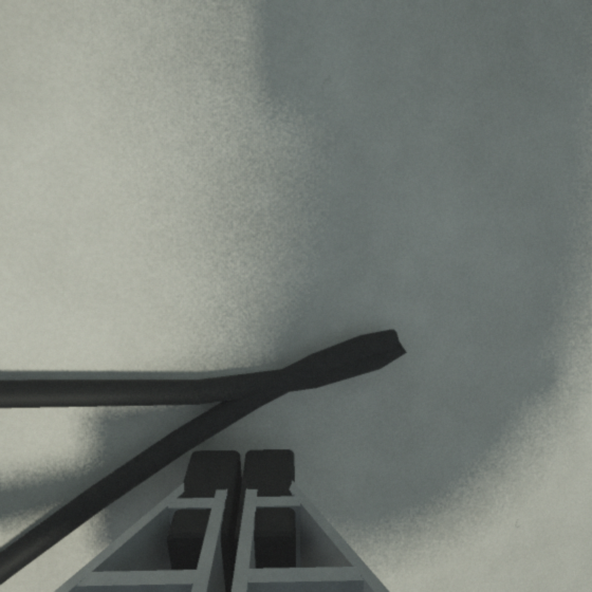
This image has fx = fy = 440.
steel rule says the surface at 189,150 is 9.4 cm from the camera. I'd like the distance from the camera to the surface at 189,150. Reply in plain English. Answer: According to the information above, 9.4 cm.
